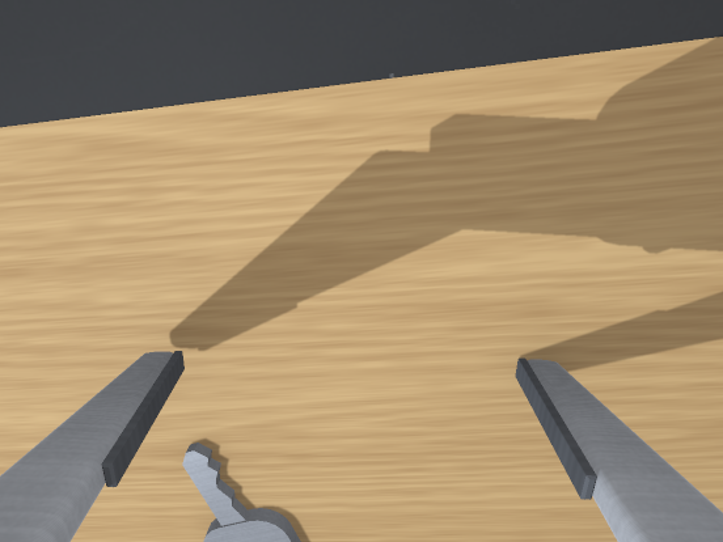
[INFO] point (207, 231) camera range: 9.5 cm.
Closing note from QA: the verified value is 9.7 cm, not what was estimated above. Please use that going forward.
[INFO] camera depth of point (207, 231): 9.7 cm.
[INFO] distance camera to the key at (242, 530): 12.4 cm.
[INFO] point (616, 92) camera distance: 8.4 cm.
